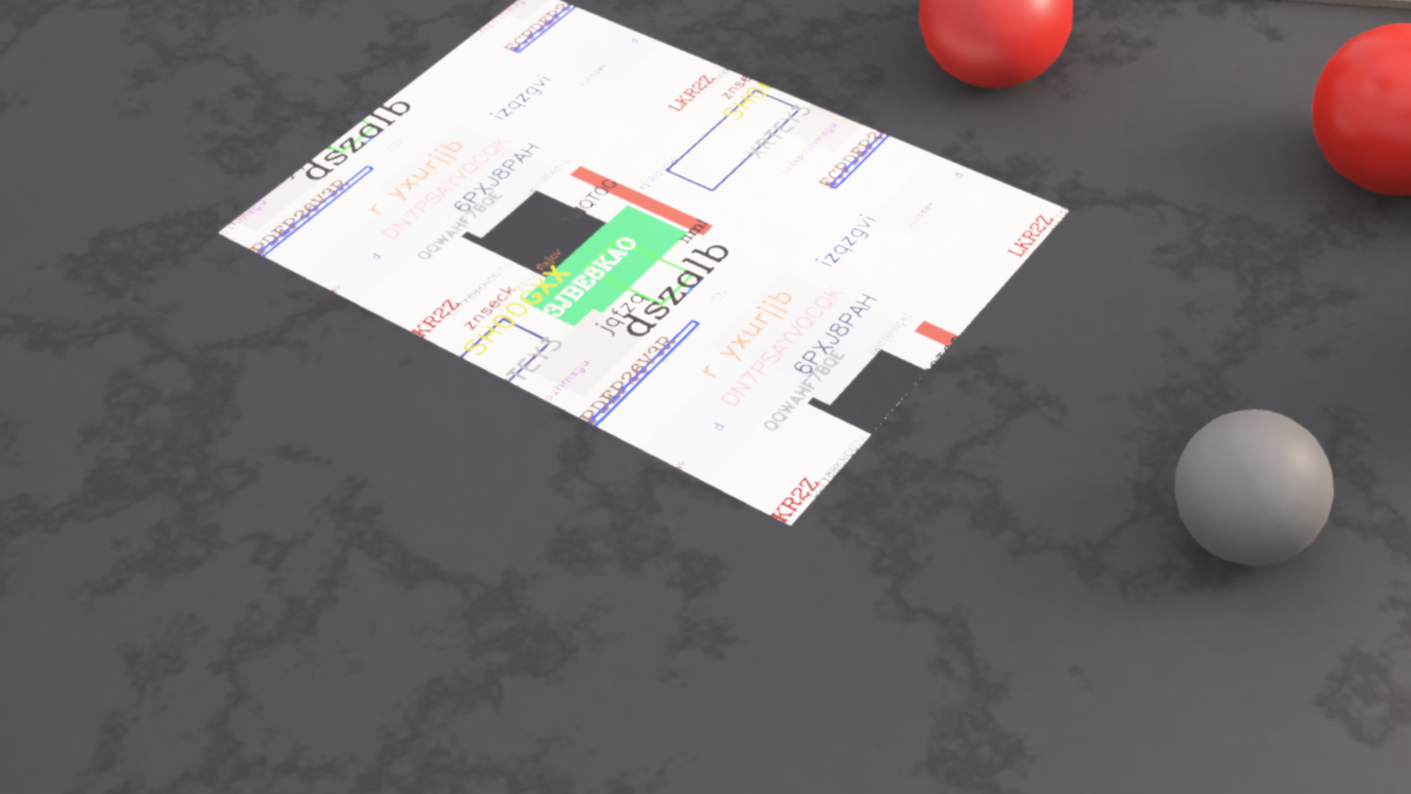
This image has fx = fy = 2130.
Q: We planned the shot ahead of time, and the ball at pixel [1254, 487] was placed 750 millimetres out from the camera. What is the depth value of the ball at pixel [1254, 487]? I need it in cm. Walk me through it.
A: Depth = 75.0 cm, as given
Answer: 75.0 cm
